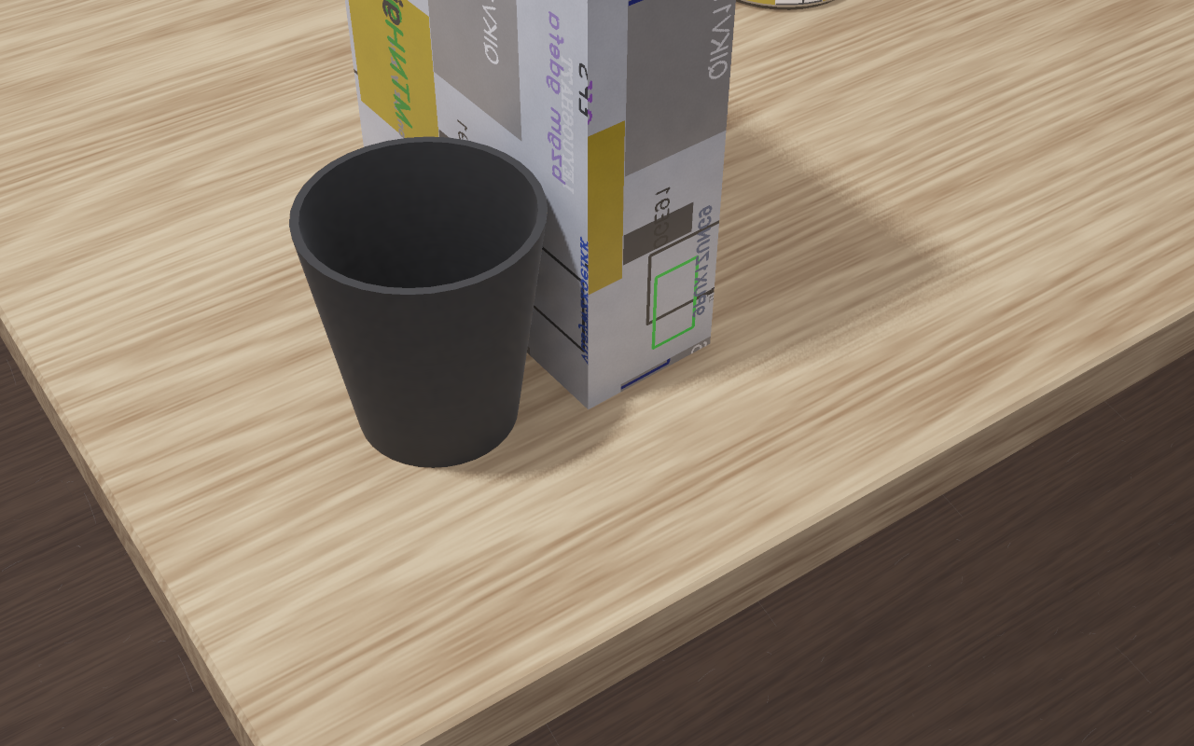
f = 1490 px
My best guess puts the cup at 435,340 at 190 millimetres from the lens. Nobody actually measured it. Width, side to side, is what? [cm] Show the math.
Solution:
Distance ≈ 46.9 cm
Opposite edges: (308, 283), (531, 316)
Size in the image = √((531 − 308)² + (316 − 283)²) = 225 px
True size = distance × size in the image ÷ focal length = 46.9 × 225 ÷ 1490 = 7.1 cm
